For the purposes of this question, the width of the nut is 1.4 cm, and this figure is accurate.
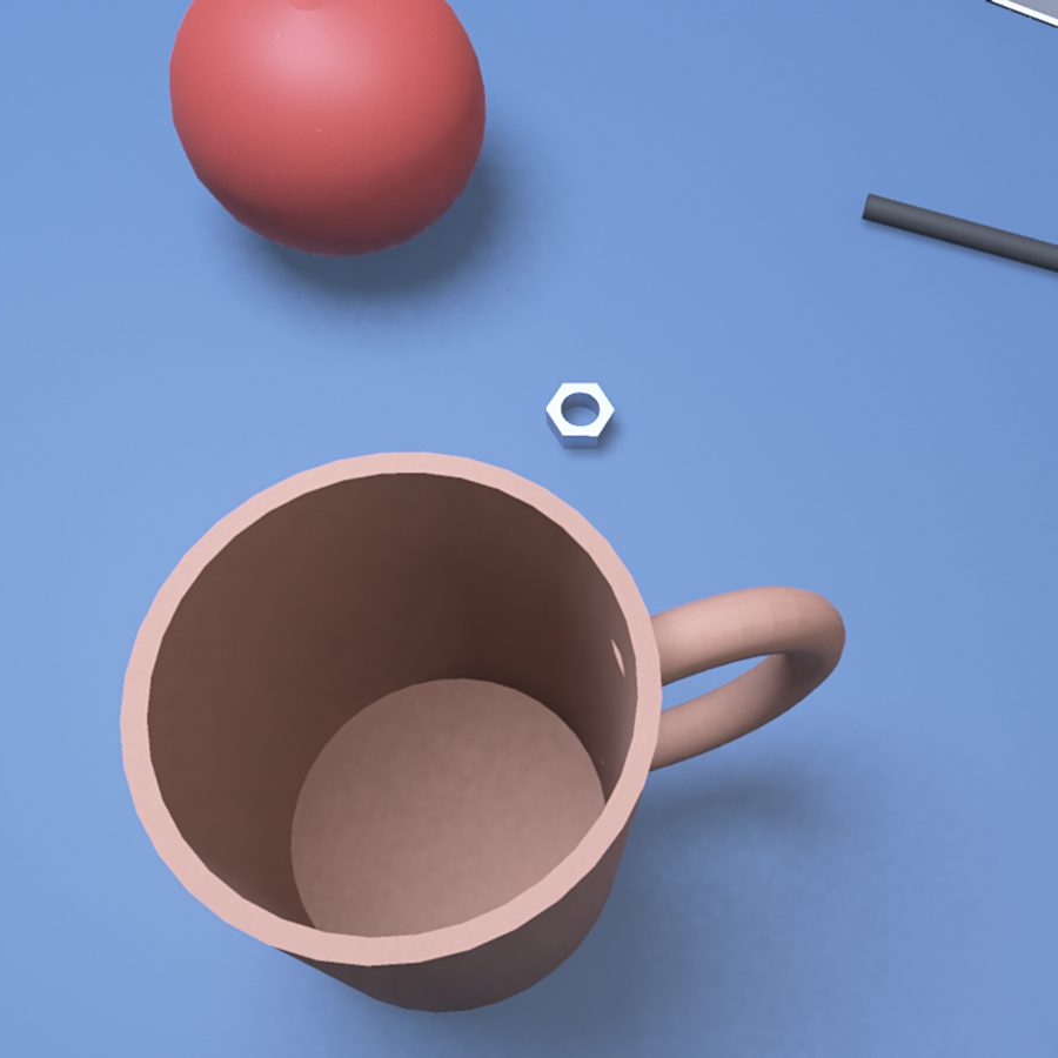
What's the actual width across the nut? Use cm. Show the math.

Physical span = 1.4 cm (as stated)
So the width is 1.4 cm.
